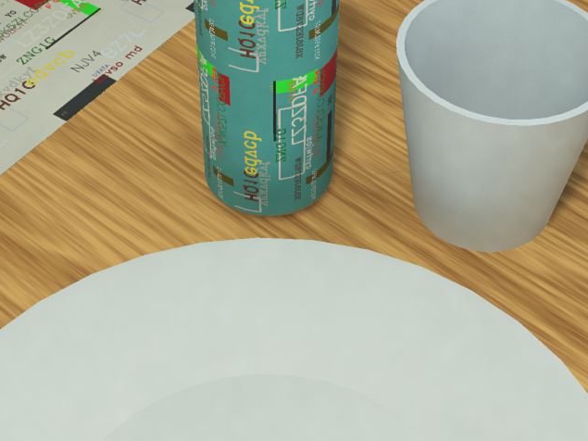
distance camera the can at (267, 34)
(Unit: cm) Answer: Somewhere near 43 centimetres.
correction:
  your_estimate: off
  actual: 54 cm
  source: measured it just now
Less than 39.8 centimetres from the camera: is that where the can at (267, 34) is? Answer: no
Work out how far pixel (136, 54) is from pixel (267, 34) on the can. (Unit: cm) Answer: Straight line: 19.6 centimetres.
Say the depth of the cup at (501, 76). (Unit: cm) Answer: 63 centimetres from the camera.
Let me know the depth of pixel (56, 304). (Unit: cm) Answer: The depth is 56.2 centimetres.
